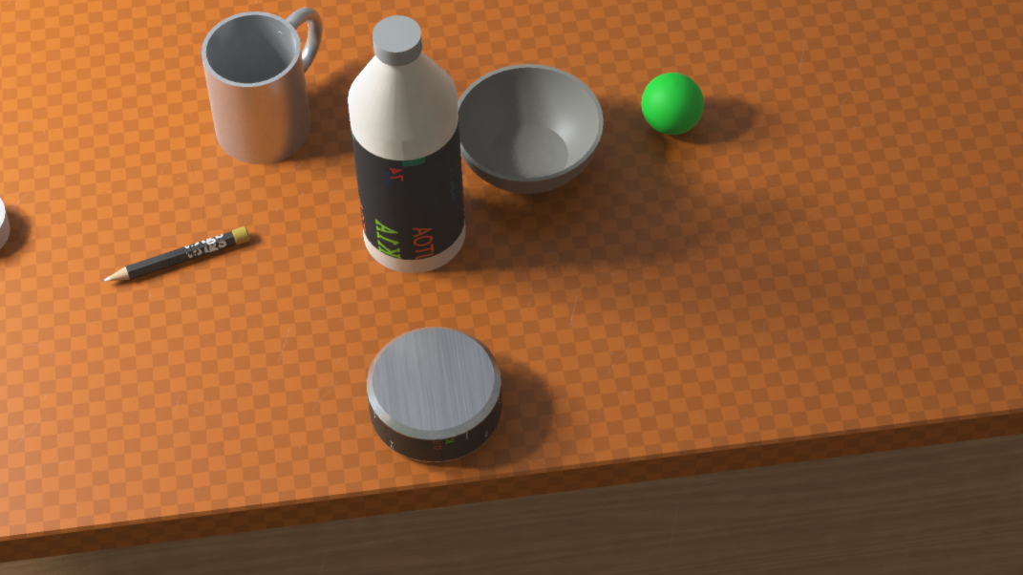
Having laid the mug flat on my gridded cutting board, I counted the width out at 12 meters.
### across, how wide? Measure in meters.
About 0.07 meters, going by the photo. Is 12 meters a typo?

